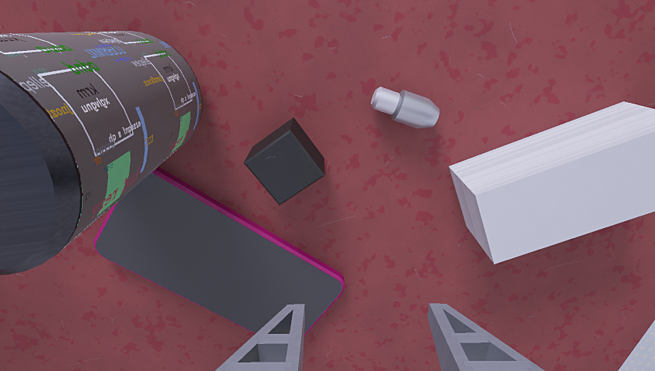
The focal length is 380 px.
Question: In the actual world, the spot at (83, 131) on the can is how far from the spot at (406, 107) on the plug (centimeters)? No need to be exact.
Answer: 14 centimetres.

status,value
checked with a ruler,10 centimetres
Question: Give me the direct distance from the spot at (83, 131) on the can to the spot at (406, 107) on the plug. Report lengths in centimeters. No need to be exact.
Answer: 10 centimetres.

